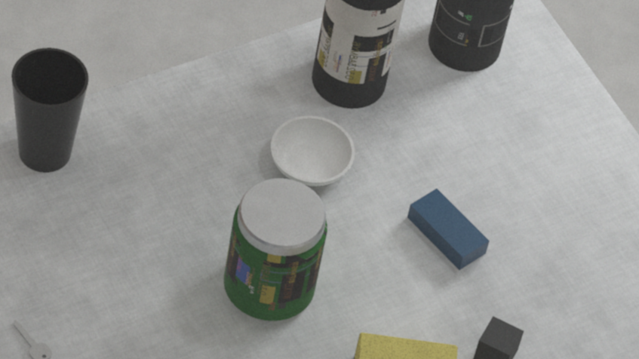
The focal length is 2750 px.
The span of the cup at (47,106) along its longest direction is 12 centimeters.
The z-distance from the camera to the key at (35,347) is 254 centimeters.
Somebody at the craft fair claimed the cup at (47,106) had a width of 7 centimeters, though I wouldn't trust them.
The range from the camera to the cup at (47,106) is 257 centimeters.
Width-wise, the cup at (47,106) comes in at 6 centimeters.
